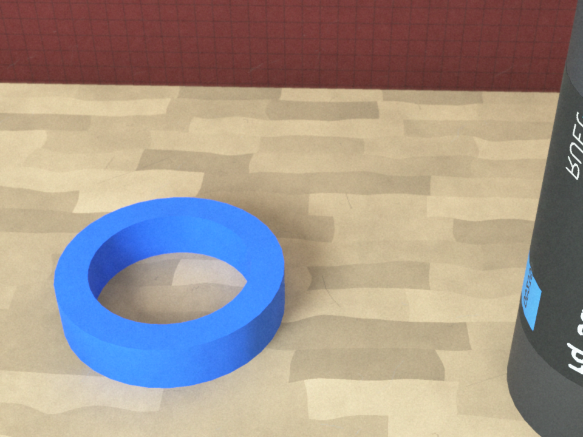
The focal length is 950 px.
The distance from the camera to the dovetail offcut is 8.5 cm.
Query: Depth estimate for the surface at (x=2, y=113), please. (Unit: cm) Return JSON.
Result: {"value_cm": 59.5}
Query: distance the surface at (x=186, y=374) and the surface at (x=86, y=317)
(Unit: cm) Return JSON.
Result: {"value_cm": 5.1}
